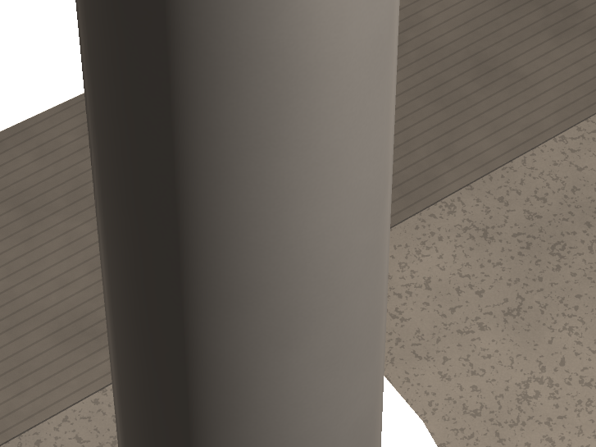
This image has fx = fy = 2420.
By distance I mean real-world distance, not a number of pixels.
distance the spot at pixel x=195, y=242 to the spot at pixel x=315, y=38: 6 centimeters.
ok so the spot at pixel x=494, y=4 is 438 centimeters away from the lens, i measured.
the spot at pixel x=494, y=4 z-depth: 438 centimeters.
